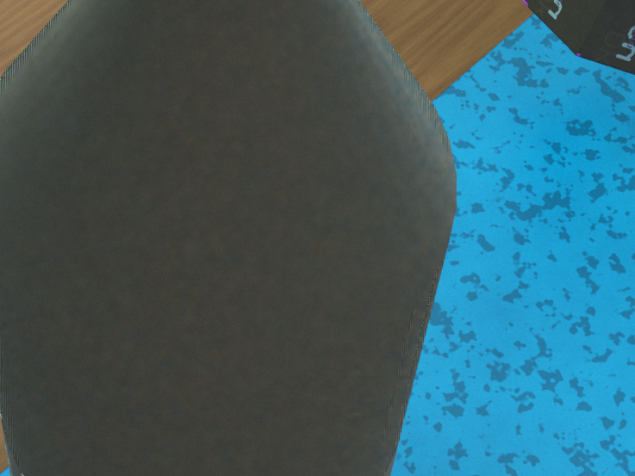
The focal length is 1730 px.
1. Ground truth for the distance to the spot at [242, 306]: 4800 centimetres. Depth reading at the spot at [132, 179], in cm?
Approx. 27.1 centimetres.
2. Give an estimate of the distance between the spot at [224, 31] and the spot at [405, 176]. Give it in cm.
Approx. 5 centimetres.
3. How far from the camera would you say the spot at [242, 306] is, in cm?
That 4800 centimetres doesn't fit this picture. I'd estimate 28 centimetres.
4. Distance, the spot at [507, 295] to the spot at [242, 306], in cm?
Approx. 30.8 centimetres.
